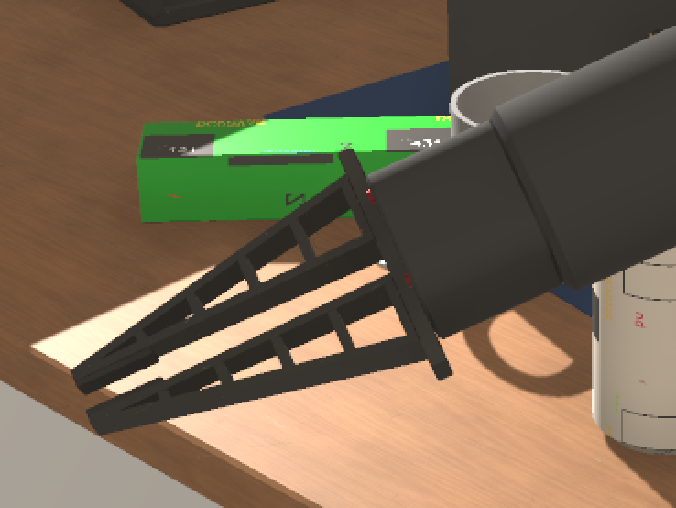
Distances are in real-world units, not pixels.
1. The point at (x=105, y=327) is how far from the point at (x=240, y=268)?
33 cm
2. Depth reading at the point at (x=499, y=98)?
135.9 cm
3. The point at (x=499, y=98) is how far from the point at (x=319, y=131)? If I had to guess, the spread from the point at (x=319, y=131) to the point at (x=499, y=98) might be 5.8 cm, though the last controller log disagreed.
10 cm
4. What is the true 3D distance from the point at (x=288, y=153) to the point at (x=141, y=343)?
41.6 cm
